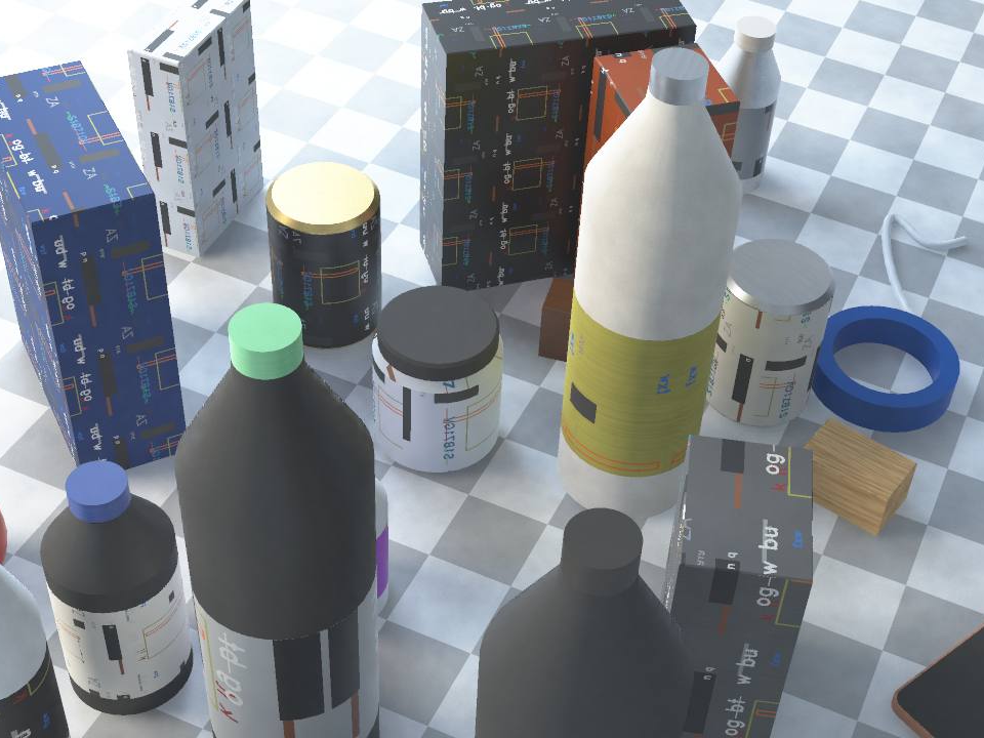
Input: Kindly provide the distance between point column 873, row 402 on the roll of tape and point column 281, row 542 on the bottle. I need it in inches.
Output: 19.8
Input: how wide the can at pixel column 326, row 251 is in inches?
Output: 2.8
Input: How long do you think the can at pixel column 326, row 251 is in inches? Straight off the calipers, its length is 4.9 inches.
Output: 4.9
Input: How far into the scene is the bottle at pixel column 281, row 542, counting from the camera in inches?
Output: 27.3
